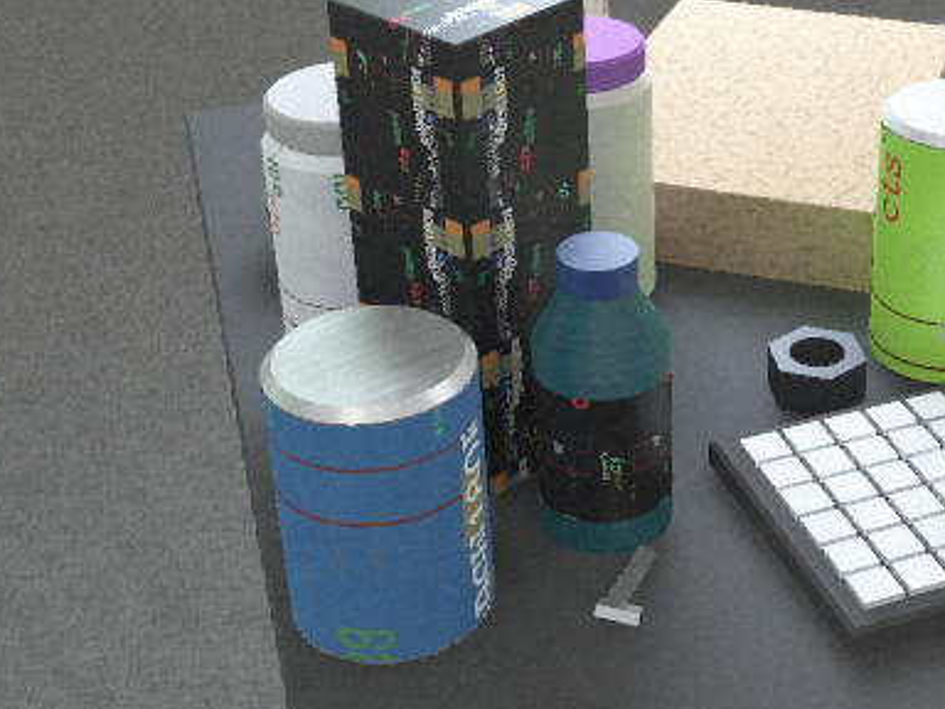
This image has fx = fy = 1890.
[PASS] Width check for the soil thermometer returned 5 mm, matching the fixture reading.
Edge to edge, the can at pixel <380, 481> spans 72 mm.
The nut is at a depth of 805 mm.
